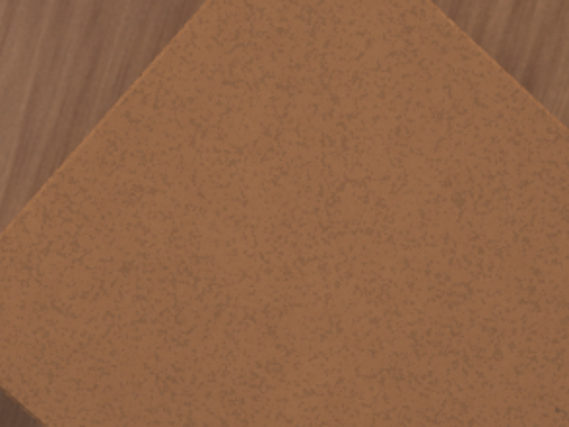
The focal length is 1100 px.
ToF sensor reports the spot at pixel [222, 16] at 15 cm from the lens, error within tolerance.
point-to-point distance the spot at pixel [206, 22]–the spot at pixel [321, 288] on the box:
4 cm
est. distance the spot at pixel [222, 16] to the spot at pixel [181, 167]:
2 cm
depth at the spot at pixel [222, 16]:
15 cm
